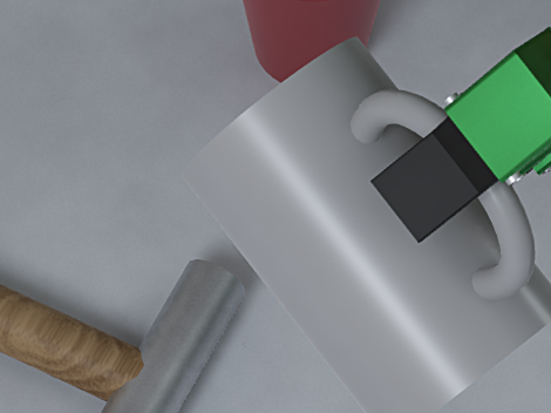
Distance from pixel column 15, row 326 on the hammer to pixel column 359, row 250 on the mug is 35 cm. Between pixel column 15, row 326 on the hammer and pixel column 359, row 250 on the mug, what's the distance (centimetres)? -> The stated value is 35 cm.
